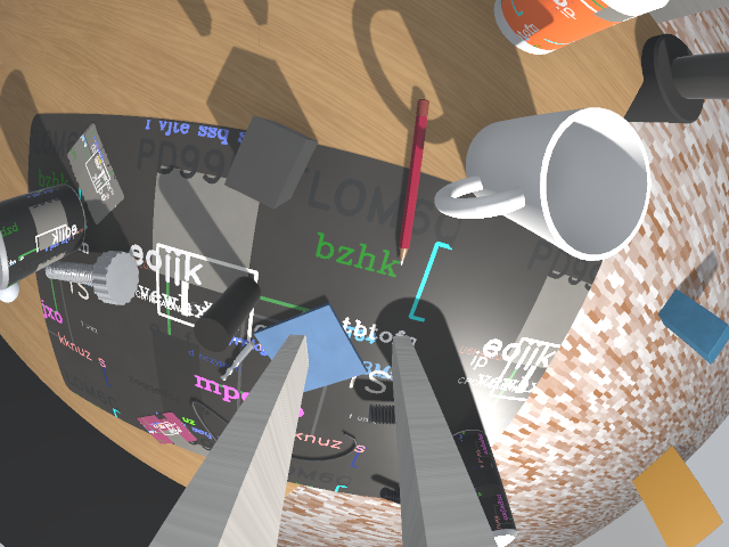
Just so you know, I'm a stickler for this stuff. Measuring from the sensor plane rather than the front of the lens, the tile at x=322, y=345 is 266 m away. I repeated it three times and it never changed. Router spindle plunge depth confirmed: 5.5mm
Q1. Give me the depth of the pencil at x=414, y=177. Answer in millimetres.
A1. approx. 211mm

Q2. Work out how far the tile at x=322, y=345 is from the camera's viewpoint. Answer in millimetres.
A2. I think there's been a mix-up: it looks like 266mm, not 266 m.

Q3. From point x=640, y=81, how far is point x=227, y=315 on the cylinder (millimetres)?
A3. approx. 397mm

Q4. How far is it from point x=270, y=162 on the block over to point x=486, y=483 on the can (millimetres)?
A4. approx. 321mm

